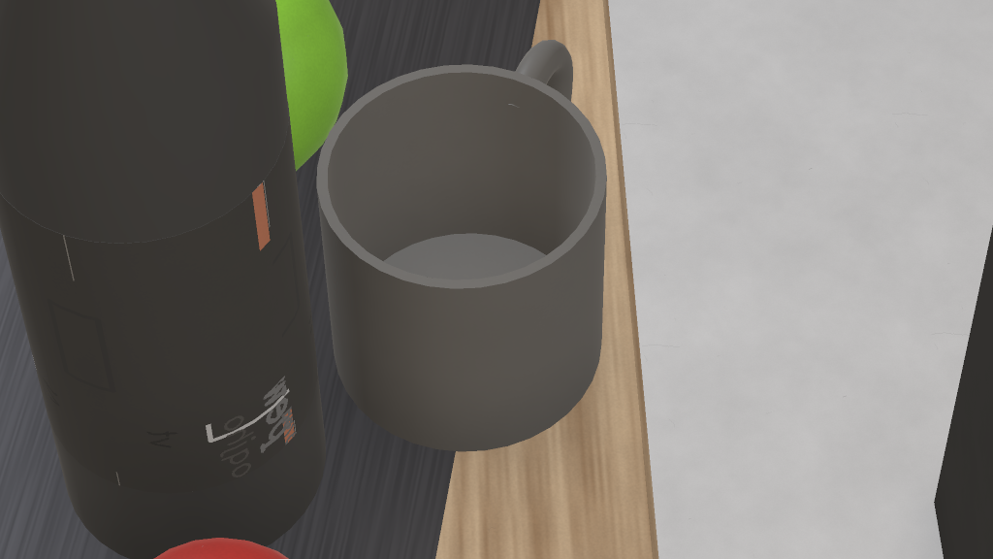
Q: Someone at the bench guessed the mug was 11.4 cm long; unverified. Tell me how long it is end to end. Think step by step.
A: Depth ≈ 76.7 cm
Opposite edges: (450, 65), (489, 448)
Size in pixels = sqrt((489 - 450)^2 + (448 - 65)^2) = 385 px
Focal length ≈ 2640 px
Real size = depth * size in pixels / focal length = 76.7 * 385 / 2640 = 11.2 cm
